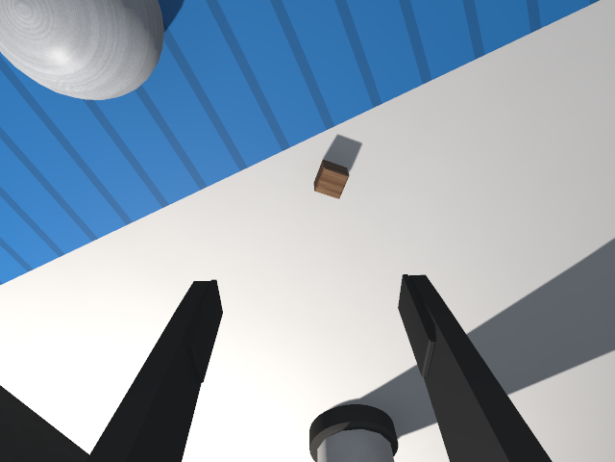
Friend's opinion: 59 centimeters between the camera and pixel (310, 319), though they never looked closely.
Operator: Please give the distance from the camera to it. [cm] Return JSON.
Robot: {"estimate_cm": 29.2}
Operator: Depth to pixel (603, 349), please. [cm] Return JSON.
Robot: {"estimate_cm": 31.4}
